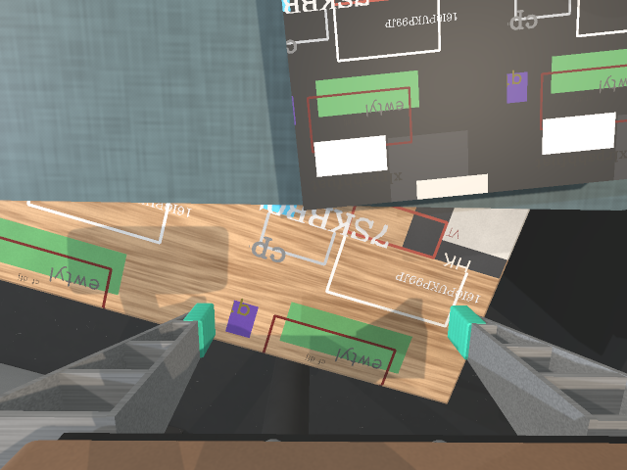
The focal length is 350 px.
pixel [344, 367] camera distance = 18.6 cm.
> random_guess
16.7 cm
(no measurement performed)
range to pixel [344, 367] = 18.6 cm.
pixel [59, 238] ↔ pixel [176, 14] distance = 12 cm.
